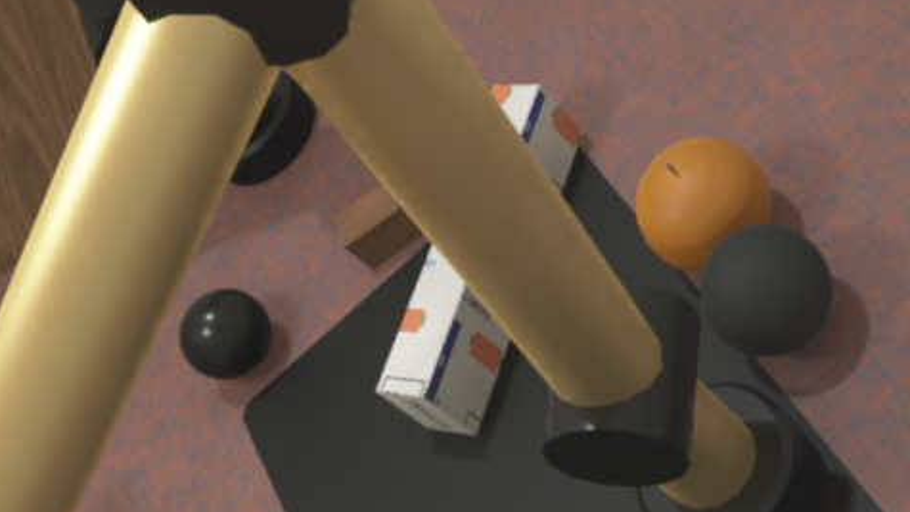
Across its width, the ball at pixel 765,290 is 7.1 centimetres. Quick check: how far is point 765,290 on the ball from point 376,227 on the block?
Straight line: 32.8 centimetres.
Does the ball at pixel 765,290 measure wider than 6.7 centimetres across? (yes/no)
Yes
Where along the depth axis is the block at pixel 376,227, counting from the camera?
It's 107.7 centimetres away.
